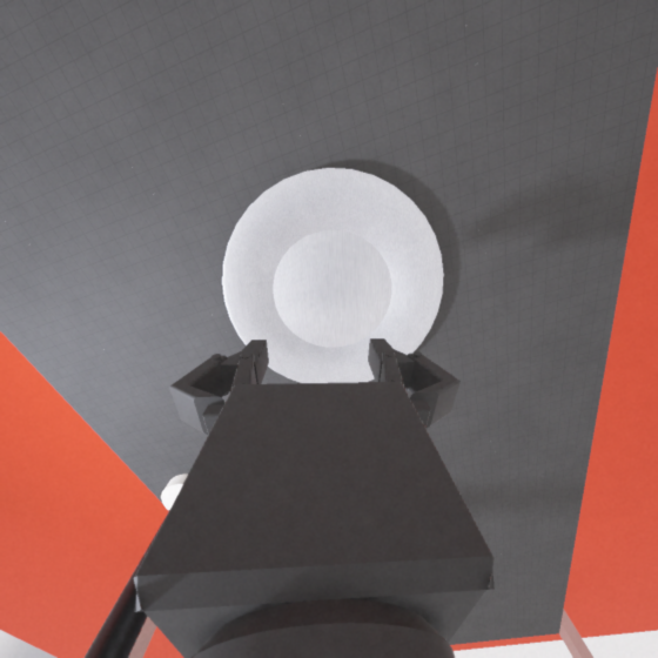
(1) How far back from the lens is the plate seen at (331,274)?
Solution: ~25.2 centimeters
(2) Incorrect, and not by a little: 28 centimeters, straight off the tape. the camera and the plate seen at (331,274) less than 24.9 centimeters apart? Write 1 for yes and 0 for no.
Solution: 0
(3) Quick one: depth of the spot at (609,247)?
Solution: ~27 centimeters
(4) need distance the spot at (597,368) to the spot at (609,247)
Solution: ~18 centimeters
